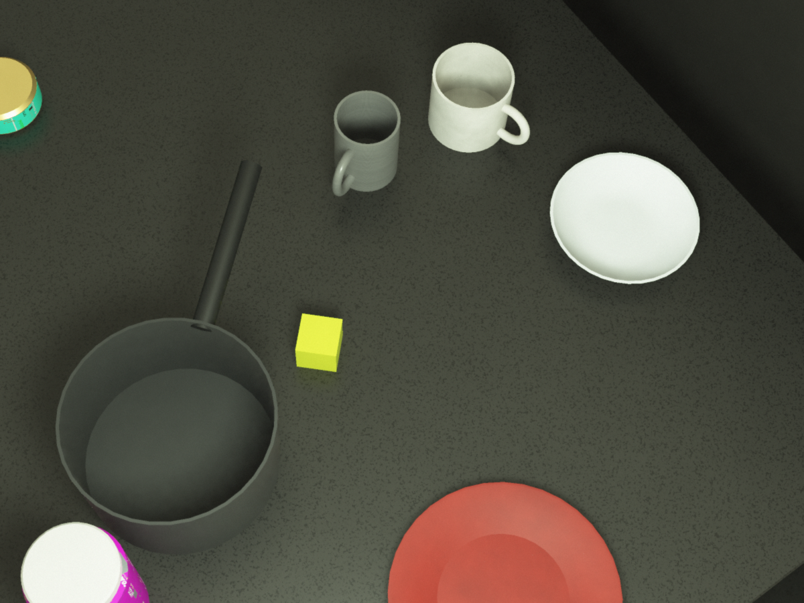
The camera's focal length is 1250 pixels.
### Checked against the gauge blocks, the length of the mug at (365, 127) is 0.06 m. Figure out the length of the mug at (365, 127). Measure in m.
0.06

